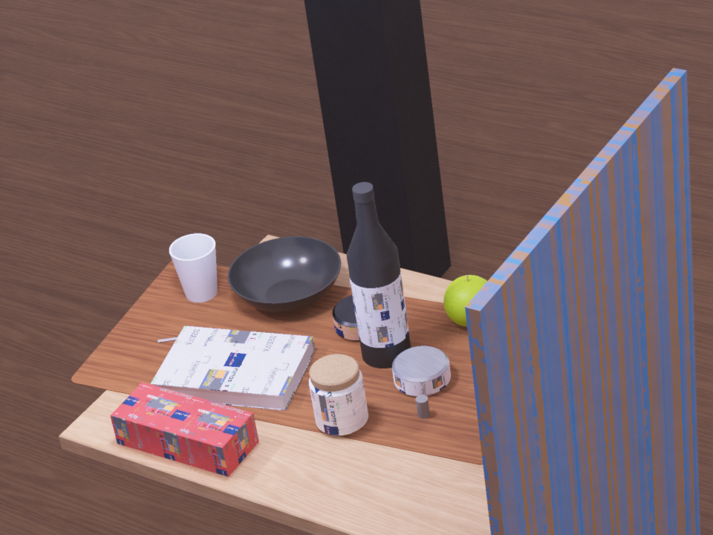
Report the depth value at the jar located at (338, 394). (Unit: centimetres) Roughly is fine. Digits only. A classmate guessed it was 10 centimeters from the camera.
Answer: 273
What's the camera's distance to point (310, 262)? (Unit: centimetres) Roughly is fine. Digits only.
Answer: 311
